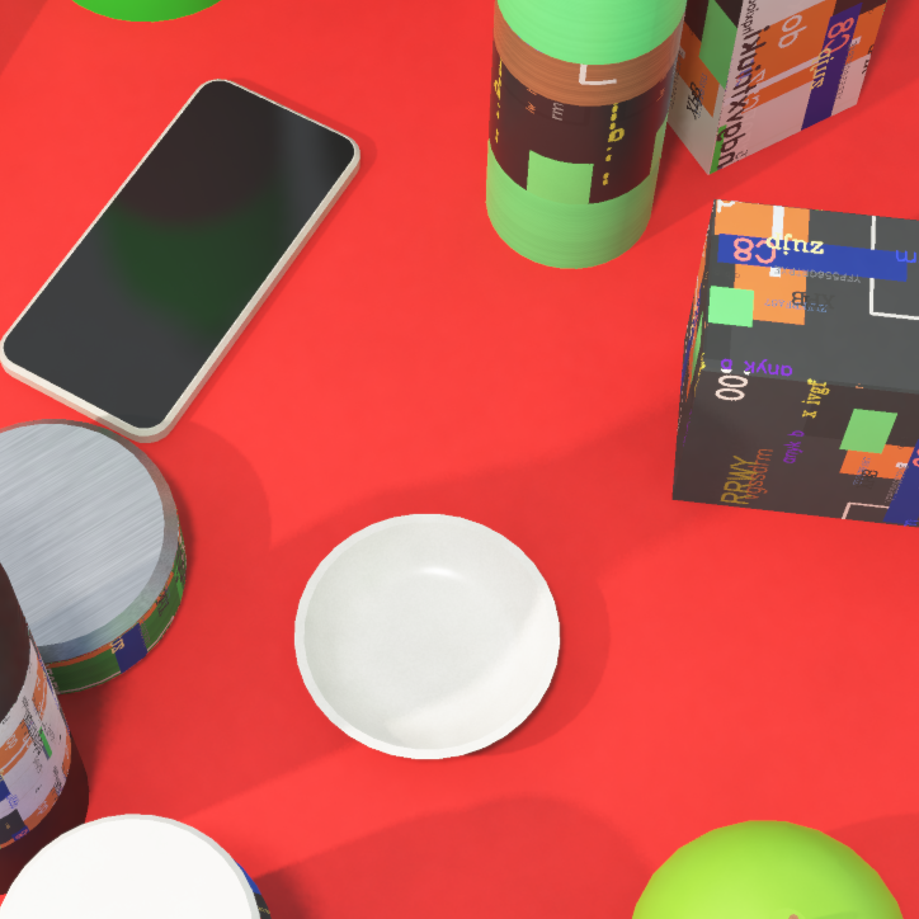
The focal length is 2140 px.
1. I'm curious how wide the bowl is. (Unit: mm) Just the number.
83
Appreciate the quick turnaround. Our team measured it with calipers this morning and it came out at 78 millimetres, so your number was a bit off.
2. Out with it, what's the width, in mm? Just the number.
78
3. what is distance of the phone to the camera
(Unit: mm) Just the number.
705
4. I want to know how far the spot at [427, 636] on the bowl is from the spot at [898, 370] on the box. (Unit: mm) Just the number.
160
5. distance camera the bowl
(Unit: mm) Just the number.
644
